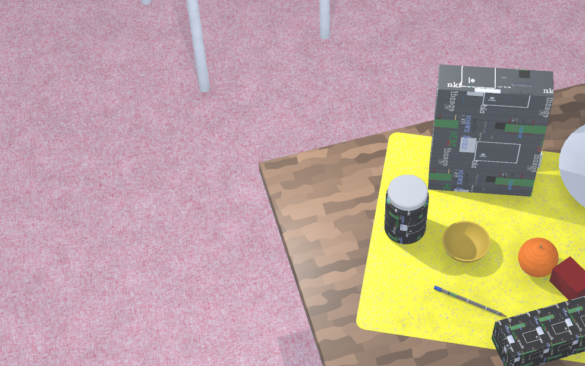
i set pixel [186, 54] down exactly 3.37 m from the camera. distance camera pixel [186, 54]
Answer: 3.37 m
